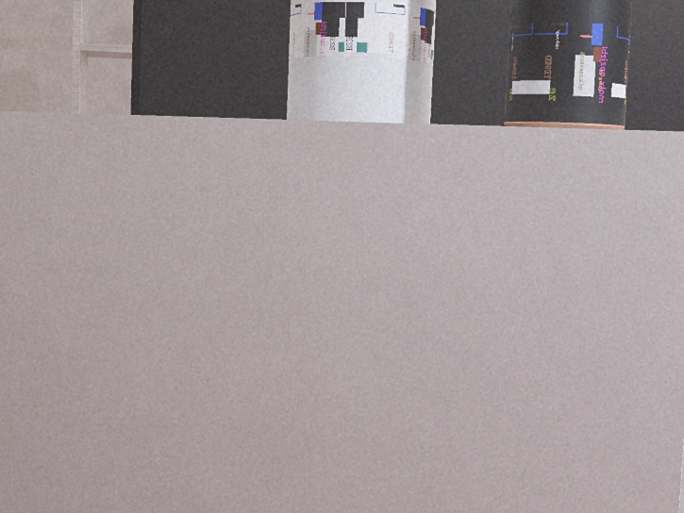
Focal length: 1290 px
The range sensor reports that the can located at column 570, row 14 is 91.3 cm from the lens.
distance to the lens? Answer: 91.3 cm
